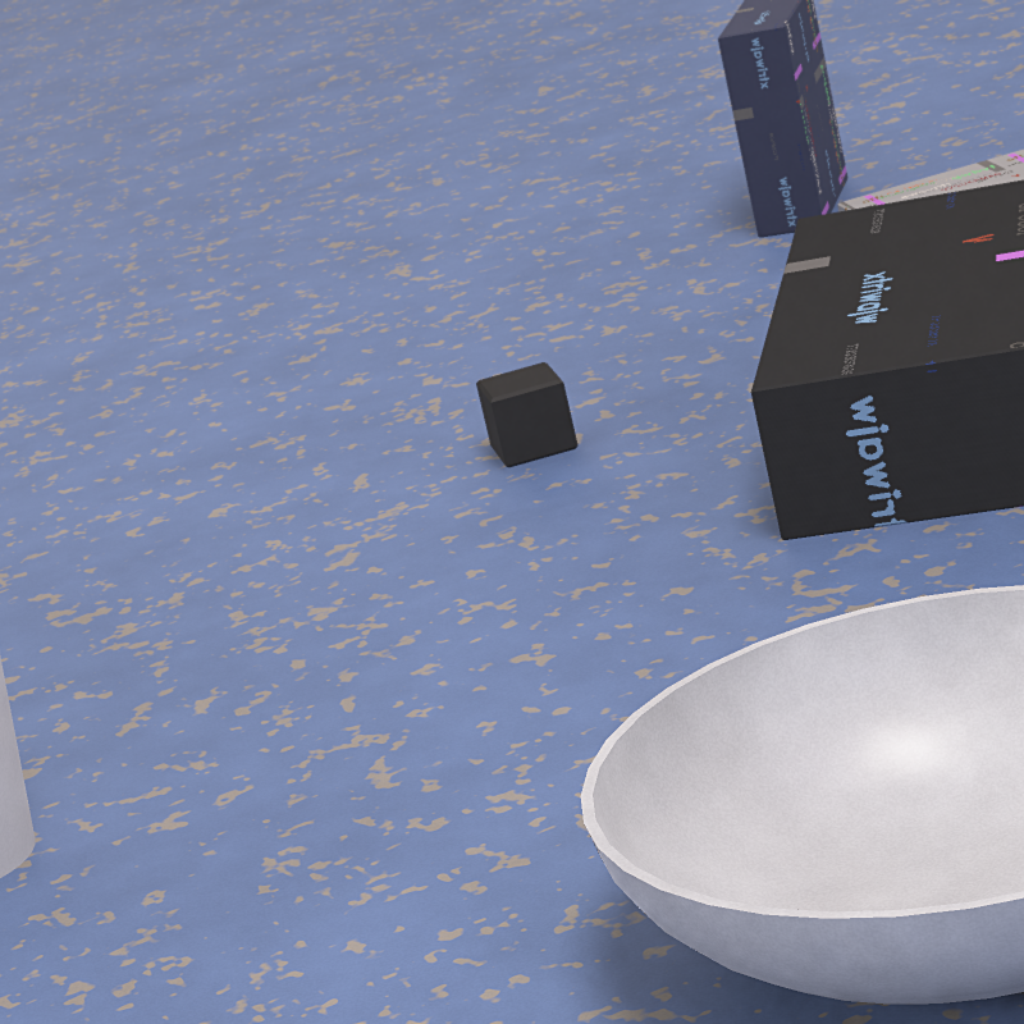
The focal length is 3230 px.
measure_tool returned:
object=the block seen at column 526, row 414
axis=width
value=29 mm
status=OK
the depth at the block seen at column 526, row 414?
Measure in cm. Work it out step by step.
Physical size ≈ 2.9 cm (given)
Opposite edges: (486, 425), (568, 403)
Apparent size = sqrt((568 - 486)^2 + (425 - 403)^2) = 85 px
Distance from the camera = focal length * physical size / apparent size = 3230 * 2.9 / 85 = 110.2 cm
